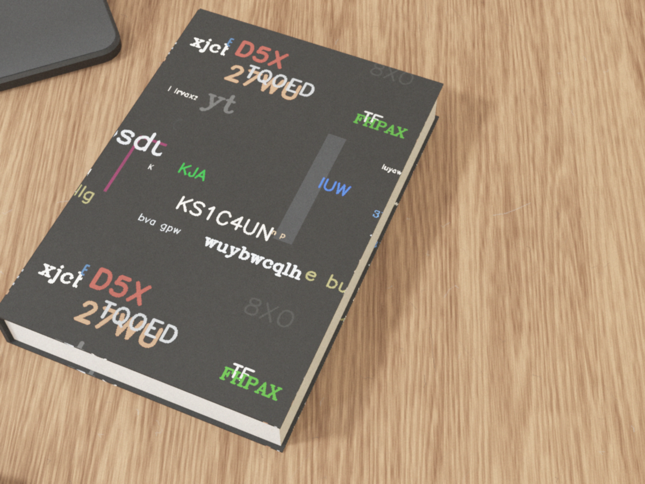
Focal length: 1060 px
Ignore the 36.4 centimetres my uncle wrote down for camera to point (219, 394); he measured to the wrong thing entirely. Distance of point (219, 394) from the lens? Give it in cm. 38.4 centimetres.
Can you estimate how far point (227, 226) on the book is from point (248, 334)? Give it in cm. 5 centimetres.
